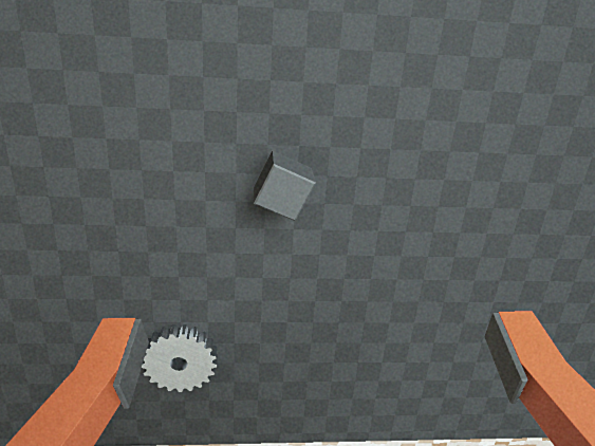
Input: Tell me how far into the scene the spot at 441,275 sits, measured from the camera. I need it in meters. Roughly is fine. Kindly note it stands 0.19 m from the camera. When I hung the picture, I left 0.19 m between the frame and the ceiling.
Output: 0.19 m.
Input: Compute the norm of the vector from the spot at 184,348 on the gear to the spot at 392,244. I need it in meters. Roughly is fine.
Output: 0.09 m.
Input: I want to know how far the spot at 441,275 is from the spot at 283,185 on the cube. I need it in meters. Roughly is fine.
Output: 0.08 m.
